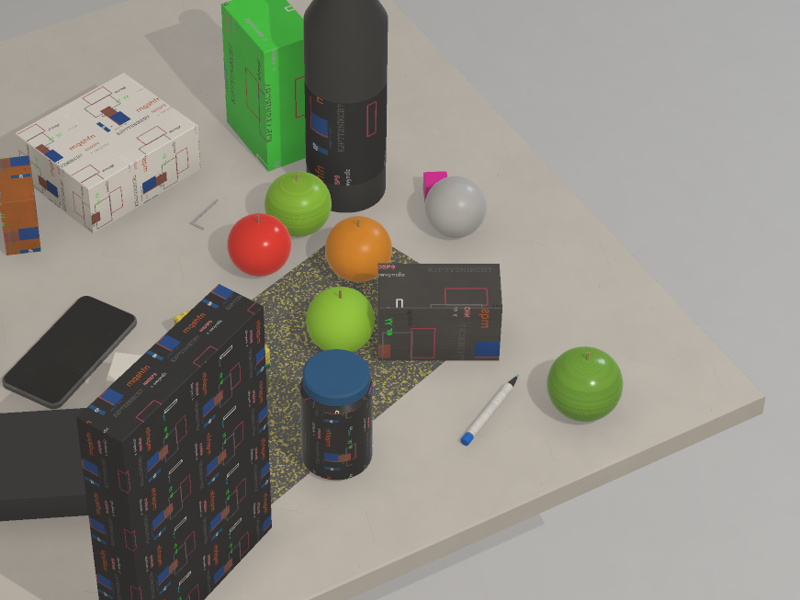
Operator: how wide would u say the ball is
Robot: 0.06 meters
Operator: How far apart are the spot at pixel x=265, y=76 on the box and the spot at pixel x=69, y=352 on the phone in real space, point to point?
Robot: 0.37 meters
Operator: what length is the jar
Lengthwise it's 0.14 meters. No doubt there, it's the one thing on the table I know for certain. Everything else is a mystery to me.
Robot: 0.14 meters
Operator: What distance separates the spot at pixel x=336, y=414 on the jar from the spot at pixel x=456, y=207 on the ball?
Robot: 0.39 meters
